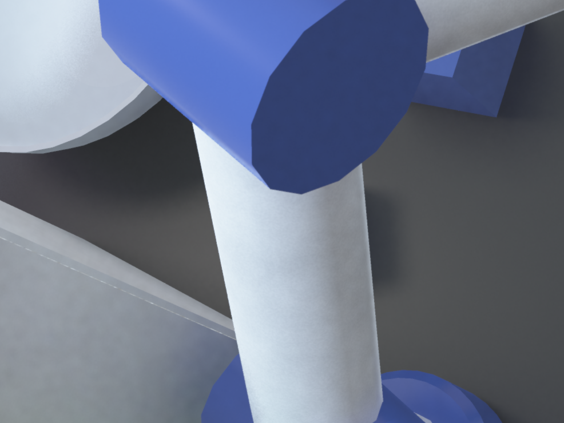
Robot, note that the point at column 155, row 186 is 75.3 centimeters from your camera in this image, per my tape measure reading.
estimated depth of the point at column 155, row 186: 75.3 centimeters
